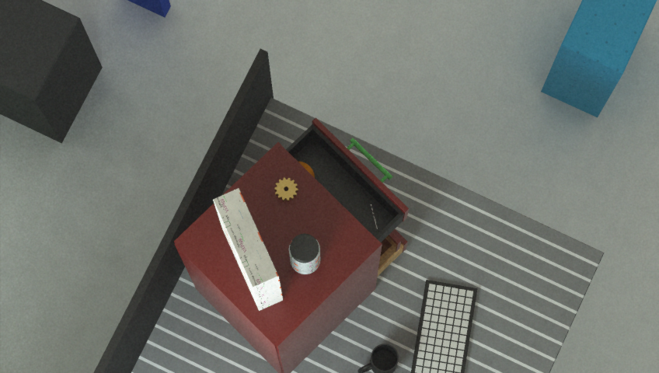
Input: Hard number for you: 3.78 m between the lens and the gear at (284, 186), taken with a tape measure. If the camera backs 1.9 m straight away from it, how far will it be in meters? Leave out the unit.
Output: 5.68
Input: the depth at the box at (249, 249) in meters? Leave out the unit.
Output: 3.45
